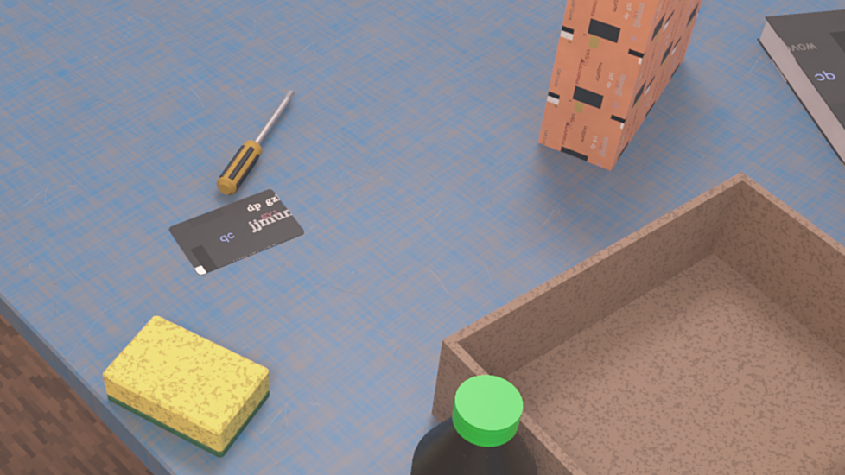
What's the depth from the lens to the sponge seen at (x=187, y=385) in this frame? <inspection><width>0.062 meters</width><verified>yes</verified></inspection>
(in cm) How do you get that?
Actual size ~ 6.2 cm (your figure)
Edges: (163, 427), (208, 340)
Apparent size = sqrt((208 - 163)**2 + (427 - 340)**2) = 98 px
Focal length ~ 1120 px
Distance = focal length * actual size / apparent size = 1120 * 6.2 / 98 = 70.9 cm
